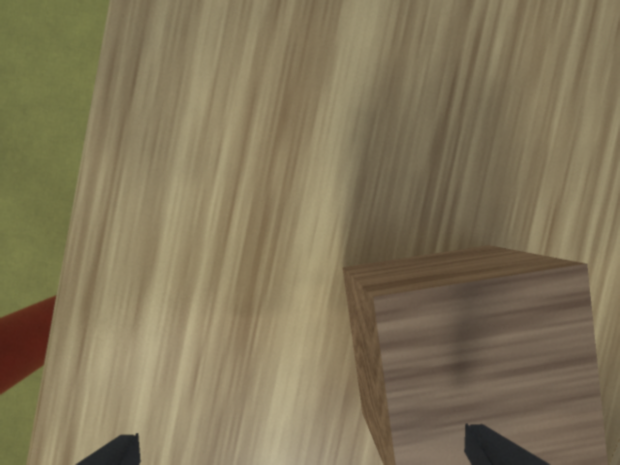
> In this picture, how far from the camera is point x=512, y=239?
18.6 cm.
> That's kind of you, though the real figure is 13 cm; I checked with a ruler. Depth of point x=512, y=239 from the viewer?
It's 13 cm.
